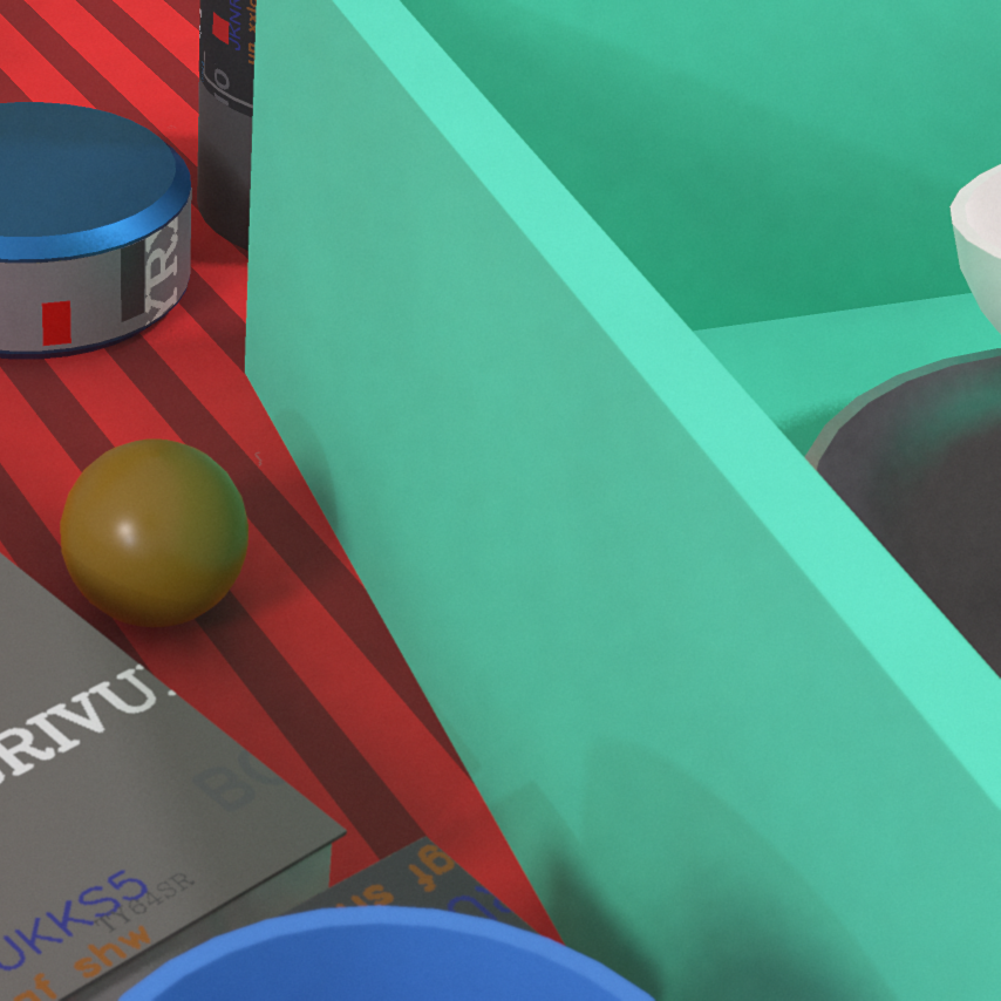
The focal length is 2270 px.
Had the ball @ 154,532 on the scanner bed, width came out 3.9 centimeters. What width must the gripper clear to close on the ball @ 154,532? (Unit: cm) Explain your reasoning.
True span = 3.9 cm (from the question)
So the width is 3.9 cm.
